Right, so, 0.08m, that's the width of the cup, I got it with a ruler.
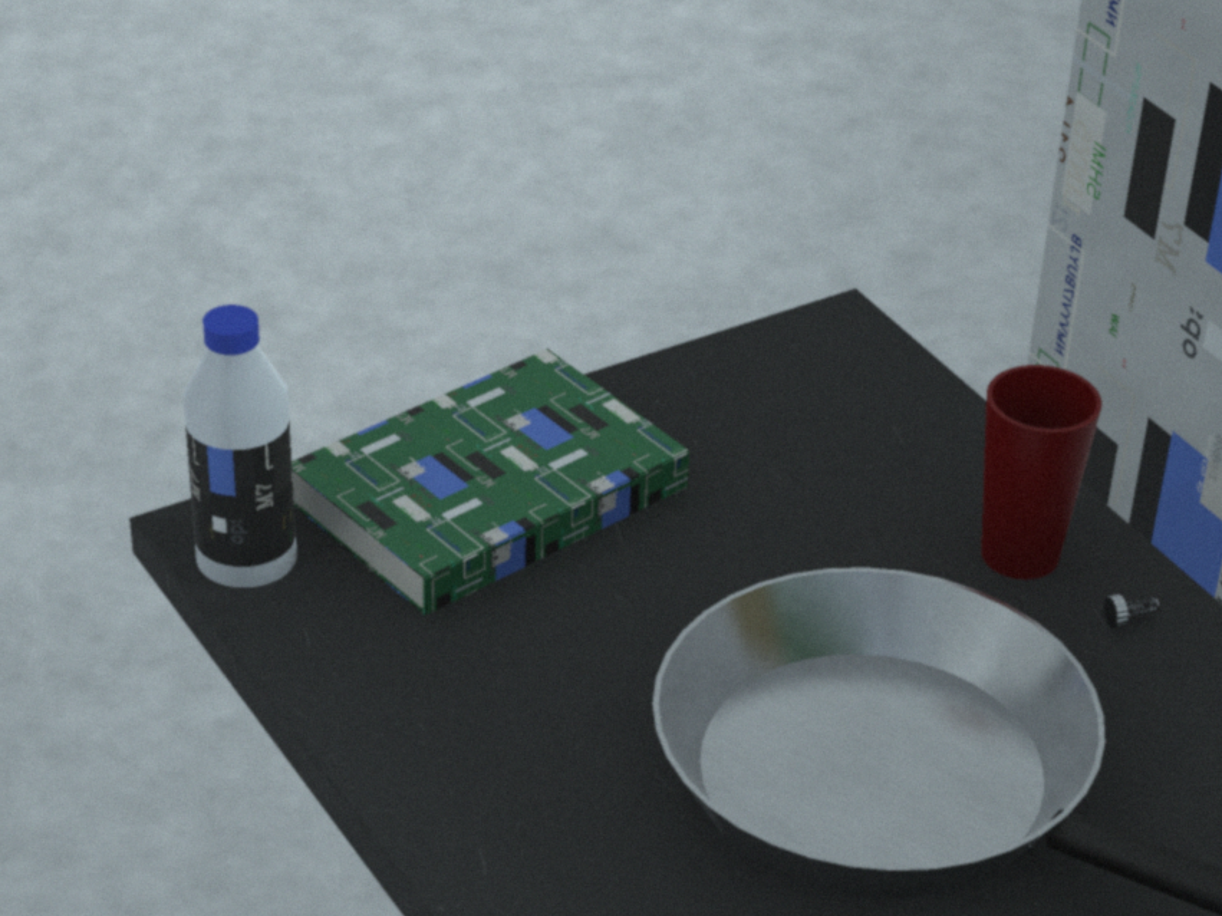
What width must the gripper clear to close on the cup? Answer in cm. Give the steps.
Physical size = 8.0 cm (from the question)
No estimate is needed, so the answer is 8.0 cm.
